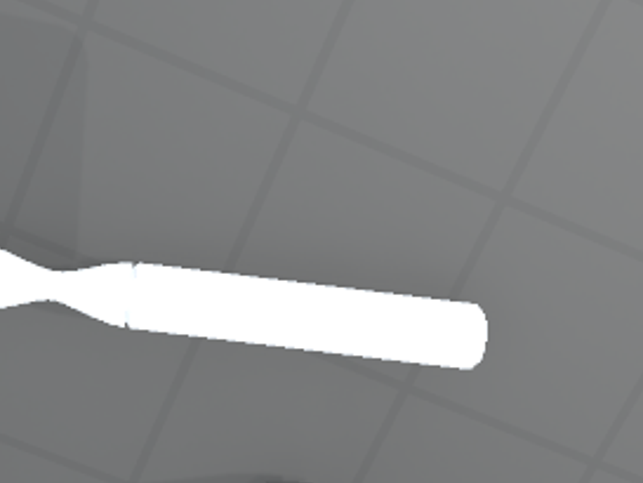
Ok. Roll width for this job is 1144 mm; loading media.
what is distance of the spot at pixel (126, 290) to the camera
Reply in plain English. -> Around 117 mm.
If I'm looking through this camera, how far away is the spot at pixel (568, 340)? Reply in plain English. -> Estimated at 129 mm.
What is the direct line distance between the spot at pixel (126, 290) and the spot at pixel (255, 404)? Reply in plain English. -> That's roughly 23 mm.
